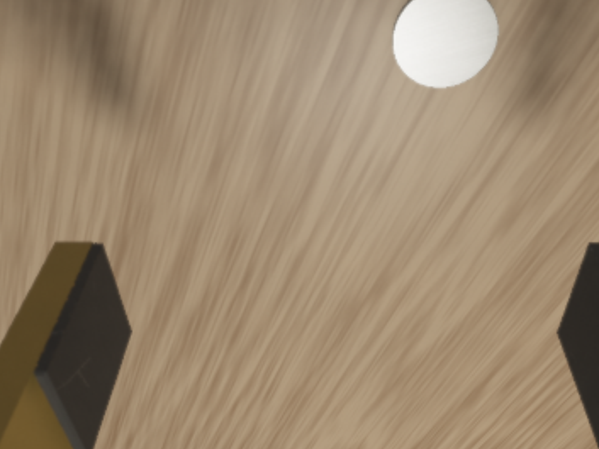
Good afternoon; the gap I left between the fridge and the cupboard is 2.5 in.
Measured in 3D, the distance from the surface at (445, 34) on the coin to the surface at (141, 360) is 5.6 in.
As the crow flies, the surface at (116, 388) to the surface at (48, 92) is 4.5 in.
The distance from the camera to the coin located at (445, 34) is 5.2 in.
